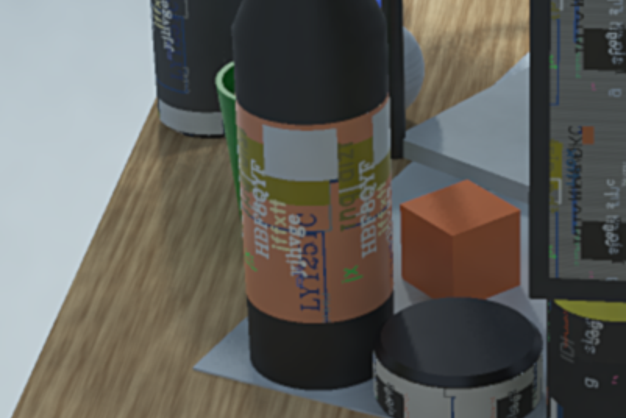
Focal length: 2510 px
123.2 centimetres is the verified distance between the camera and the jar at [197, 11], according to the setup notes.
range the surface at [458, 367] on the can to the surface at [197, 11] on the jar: 29.8 centimetres
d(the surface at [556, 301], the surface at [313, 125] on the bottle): 12.2 centimetres
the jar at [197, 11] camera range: 123.2 centimetres
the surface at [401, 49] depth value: 121.4 centimetres
